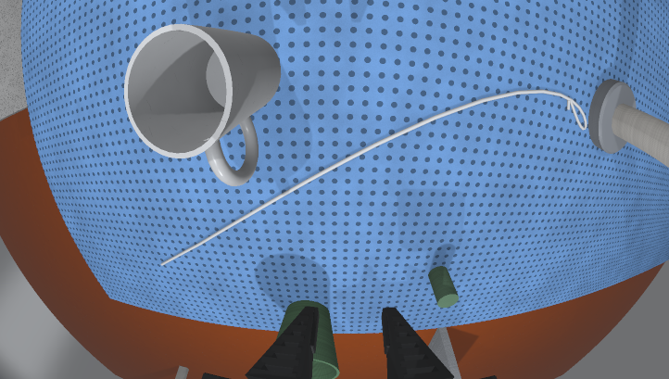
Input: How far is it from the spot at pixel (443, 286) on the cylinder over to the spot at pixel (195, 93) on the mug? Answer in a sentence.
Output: As the crow flies, the spot at pixel (443, 286) on the cylinder to the spot at pixel (195, 93) on the mug is 30.3 cm.
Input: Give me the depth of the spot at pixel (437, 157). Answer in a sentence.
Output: The camera is separated from the spot at pixel (437, 157) by 22.3 cm.
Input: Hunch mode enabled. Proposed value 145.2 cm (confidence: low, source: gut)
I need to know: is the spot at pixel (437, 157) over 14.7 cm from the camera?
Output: Yes.
